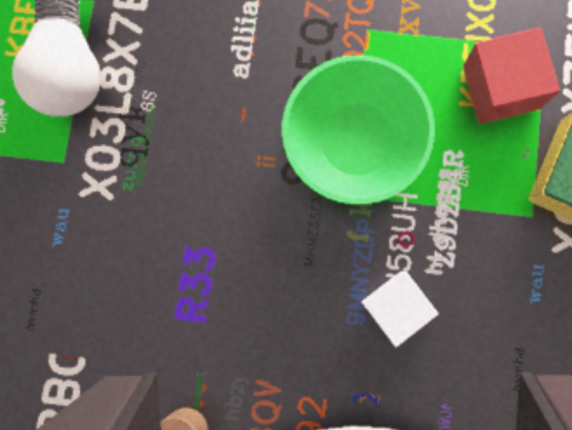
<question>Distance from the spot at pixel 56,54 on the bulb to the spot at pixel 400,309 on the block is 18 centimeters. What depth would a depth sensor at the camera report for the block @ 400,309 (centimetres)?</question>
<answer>It's 25.3 centimeters away.</answer>
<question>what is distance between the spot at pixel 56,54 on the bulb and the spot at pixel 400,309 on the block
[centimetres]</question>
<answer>18 centimeters</answer>
